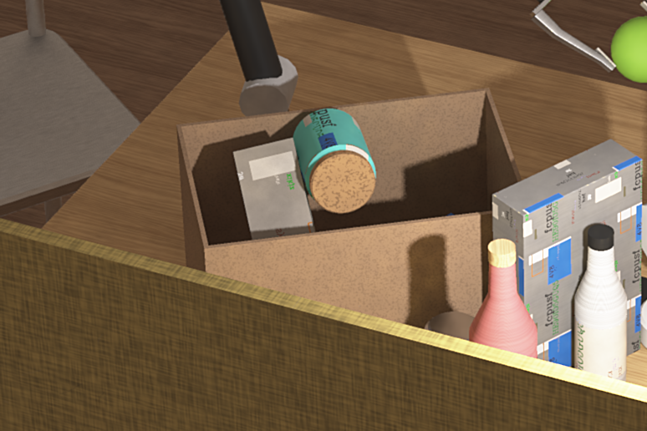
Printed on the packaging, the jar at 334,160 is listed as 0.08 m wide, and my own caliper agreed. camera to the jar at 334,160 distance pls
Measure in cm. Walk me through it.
True span = 8.0 cm, as given
Endpoints: (301, 172), (367, 149)
Apparent span = sqrt((367 - 301)^2 + (172 - 149)^2) = 70 px
Focal length ≈ 3780 px
Distance = focal length * true span / apparent span = 3780 * 8.0 / 70 = 432.0 cm
